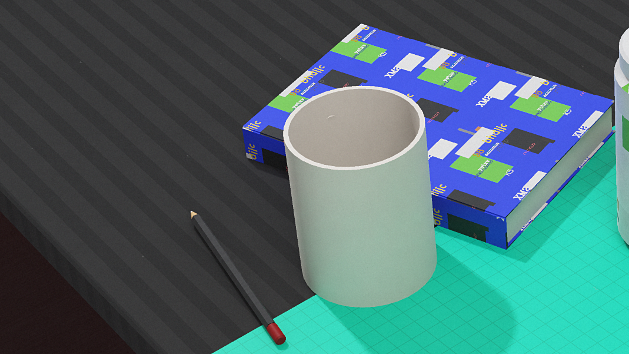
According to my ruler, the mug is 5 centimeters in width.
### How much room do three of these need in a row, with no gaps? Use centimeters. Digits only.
15

